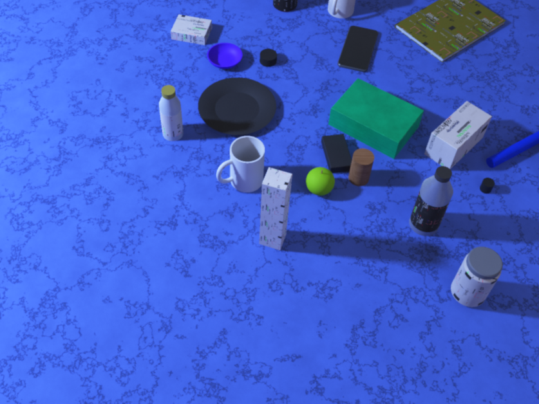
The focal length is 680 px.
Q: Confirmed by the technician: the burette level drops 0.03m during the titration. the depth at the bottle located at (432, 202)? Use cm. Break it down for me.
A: Real span: about 5.8 cm
Opposite edges: (418, 195), (447, 206)
Span in the image = sqrt((447 - 418)^2 + (206 - 195)^2) = 31 px
Depth = focal length * real span / span in the image = 680 * 5.8 / 31 = 127.2 cm
